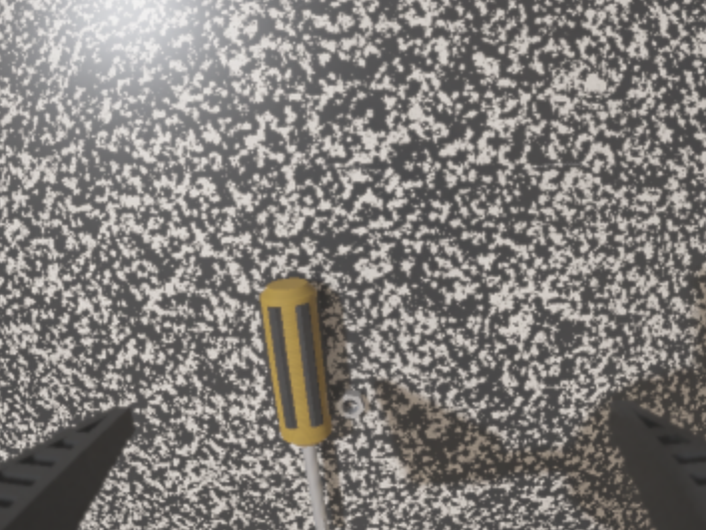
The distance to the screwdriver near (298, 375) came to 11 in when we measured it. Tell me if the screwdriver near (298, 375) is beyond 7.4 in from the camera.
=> Yes
